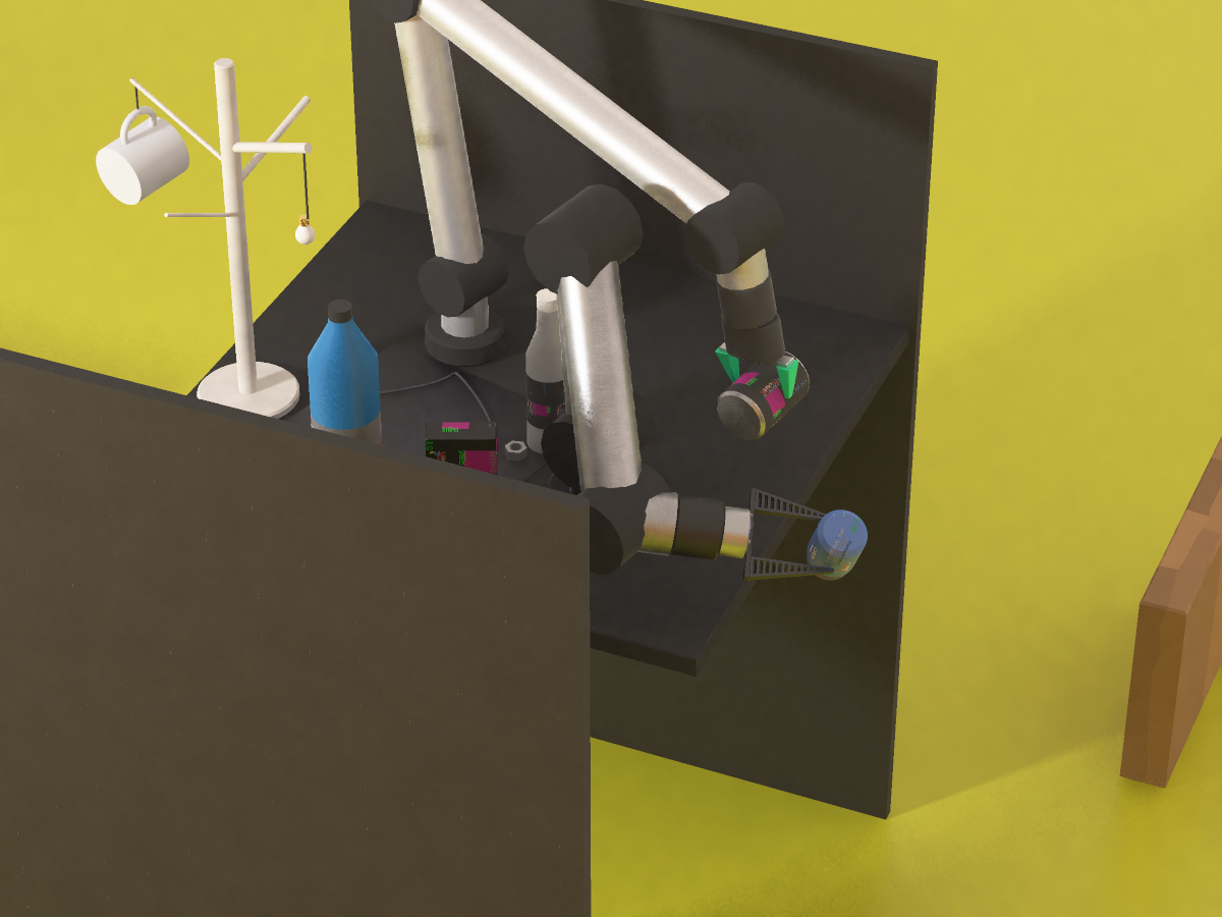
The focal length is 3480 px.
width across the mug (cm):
12
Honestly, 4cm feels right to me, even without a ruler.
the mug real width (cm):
12
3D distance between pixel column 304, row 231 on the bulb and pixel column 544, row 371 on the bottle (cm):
36
